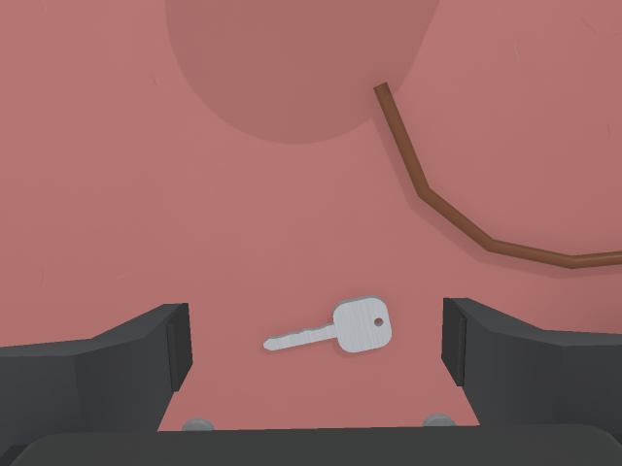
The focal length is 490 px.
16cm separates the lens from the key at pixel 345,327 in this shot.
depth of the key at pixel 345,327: 16cm.
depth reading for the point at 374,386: 16.8cm.
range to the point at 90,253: 15.7cm.
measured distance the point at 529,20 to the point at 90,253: 14.9cm.
